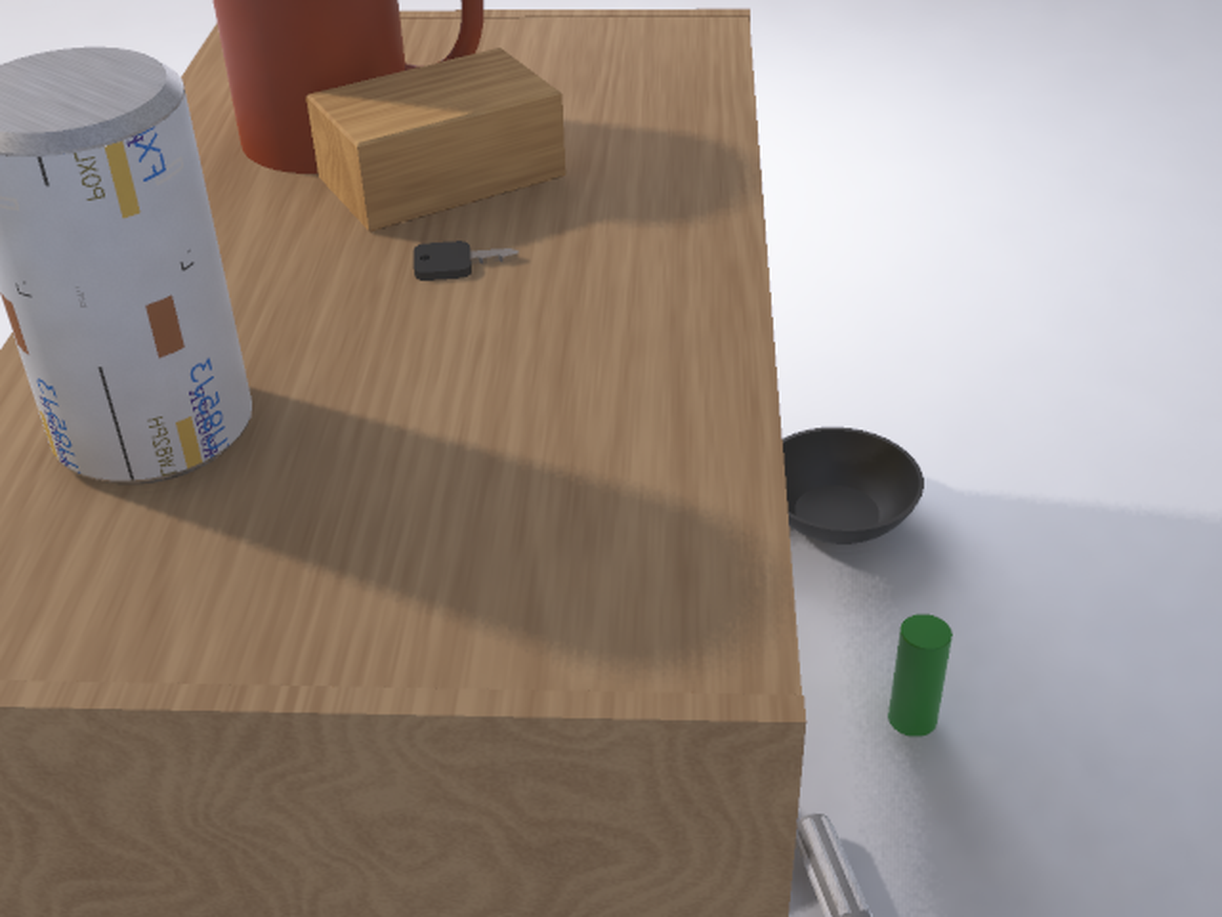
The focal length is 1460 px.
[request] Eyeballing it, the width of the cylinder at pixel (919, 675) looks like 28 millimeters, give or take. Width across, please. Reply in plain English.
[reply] I'd estimate 25 millimeters.
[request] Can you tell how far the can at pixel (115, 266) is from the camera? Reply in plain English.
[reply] Roughly 416 millimeters from the viewpoint.
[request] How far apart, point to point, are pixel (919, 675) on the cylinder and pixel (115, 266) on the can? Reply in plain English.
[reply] Somewhere around 477 millimeters.
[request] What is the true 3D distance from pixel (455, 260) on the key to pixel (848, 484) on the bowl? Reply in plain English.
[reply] That's roughly 438 millimeters.
